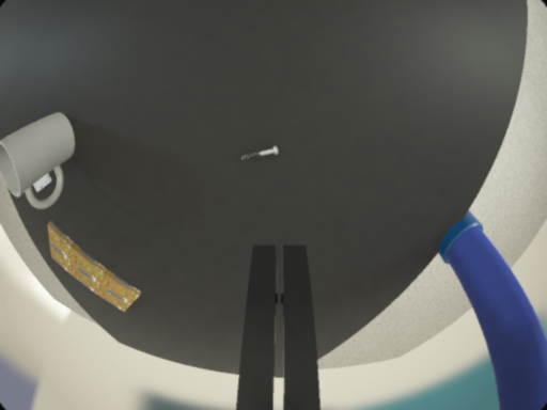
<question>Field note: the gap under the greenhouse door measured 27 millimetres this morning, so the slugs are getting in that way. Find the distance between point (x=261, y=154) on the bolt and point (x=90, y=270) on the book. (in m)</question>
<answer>0.421</answer>
